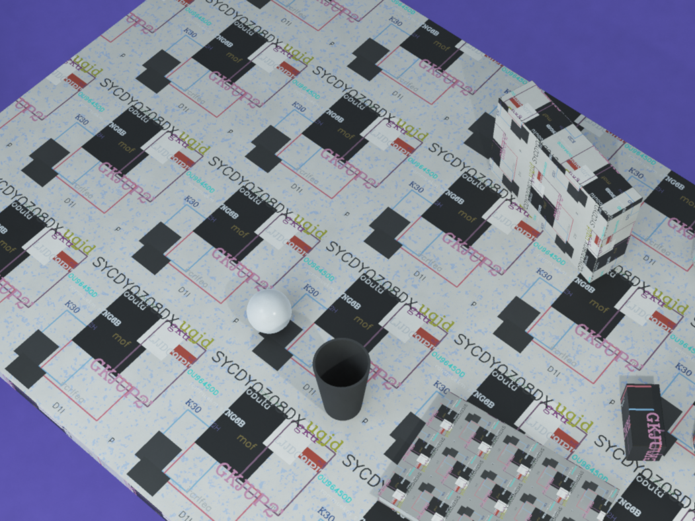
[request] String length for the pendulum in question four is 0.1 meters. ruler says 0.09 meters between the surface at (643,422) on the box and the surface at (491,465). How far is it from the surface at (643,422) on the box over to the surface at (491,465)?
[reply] 0.09 meters.
